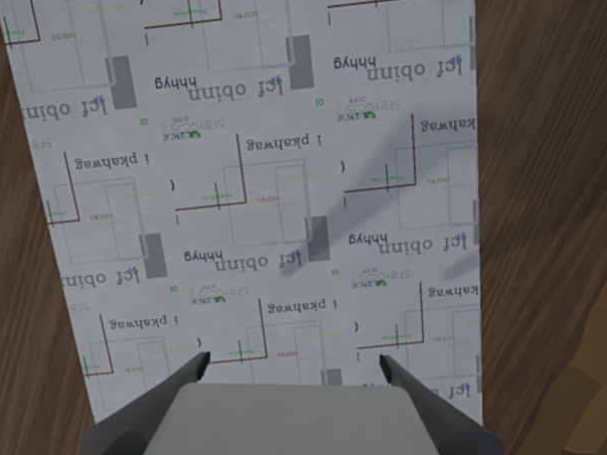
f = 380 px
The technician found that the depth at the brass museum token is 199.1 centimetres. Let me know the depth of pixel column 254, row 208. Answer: 18.4 centimetres
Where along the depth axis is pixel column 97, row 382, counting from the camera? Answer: 20 centimetres
